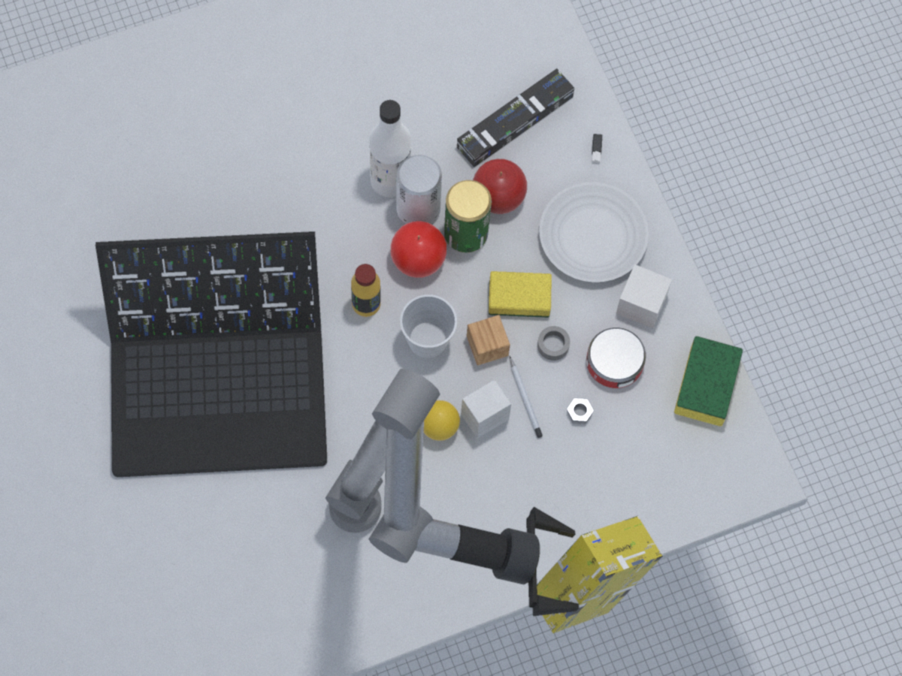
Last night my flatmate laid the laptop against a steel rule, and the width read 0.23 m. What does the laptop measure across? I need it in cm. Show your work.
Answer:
True span = 23.0 cm (from the question)
Answer: 23.0 cm
